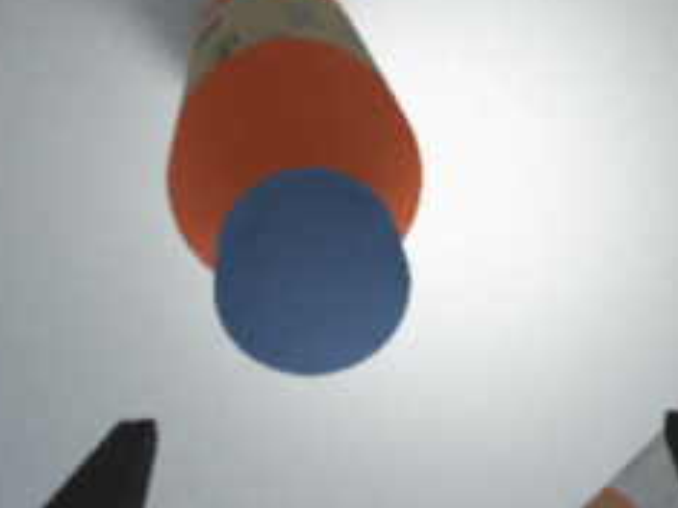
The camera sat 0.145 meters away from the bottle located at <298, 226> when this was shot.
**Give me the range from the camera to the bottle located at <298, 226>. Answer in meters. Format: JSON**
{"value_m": 0.145}

